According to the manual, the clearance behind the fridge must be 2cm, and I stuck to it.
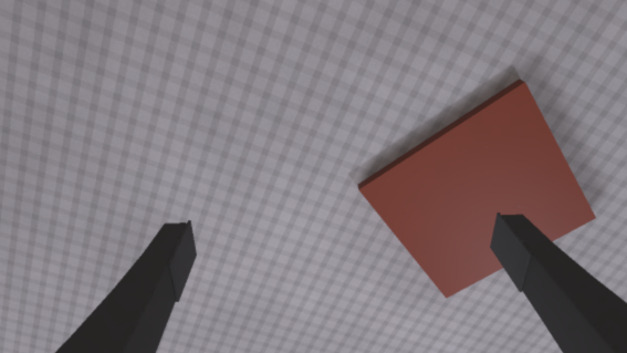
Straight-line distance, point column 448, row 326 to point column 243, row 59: 21cm.
